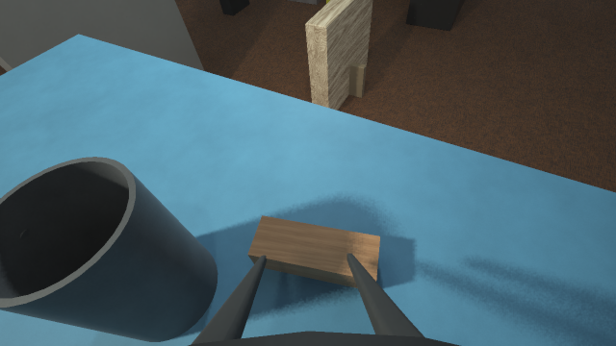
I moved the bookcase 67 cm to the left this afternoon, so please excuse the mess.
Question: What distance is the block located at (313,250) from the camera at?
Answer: 18.6 cm.

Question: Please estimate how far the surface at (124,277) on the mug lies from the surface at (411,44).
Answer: 237.3 cm.

